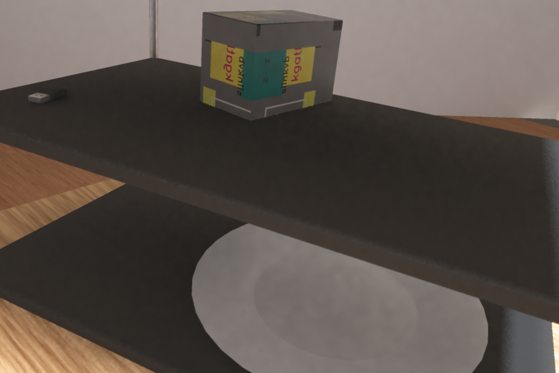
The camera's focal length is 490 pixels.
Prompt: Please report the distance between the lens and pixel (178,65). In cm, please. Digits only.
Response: 57.5

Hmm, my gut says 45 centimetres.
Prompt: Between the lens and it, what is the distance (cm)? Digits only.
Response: 57.5

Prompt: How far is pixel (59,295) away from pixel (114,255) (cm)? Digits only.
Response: 6.9

